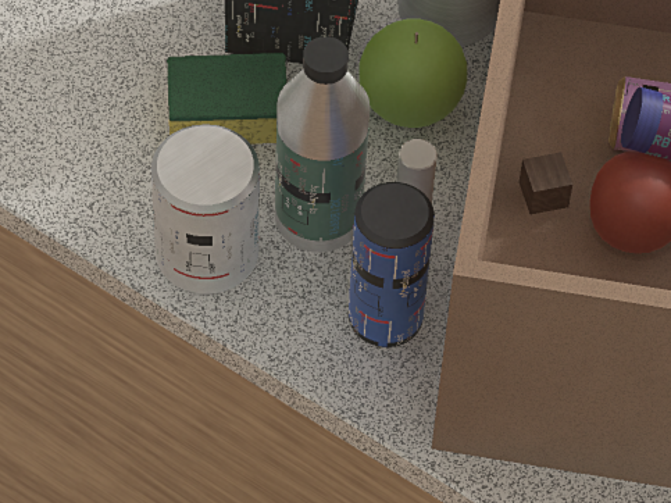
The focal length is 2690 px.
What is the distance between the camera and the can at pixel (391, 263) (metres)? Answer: About 1.79 meters
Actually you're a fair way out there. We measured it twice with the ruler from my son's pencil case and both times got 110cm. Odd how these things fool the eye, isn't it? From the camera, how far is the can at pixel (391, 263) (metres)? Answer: 1.1 meters
